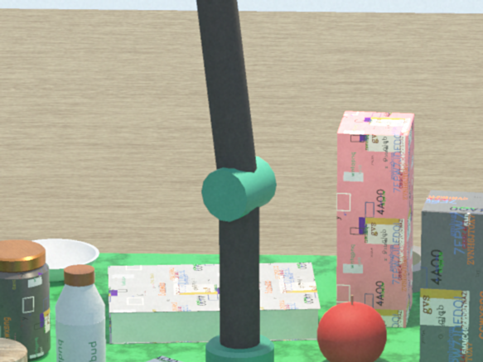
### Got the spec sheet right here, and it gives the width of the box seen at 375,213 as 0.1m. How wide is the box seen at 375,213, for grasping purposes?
From what you told me, 0.1m.

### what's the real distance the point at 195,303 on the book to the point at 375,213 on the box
Straight line: 0.27m.

